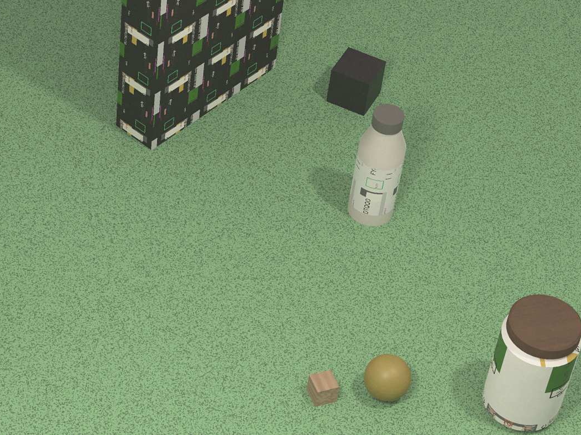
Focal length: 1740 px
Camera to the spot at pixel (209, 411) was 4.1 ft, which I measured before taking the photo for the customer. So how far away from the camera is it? 4.1 ft
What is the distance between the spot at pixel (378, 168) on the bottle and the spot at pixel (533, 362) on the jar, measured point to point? about 0.7 ft
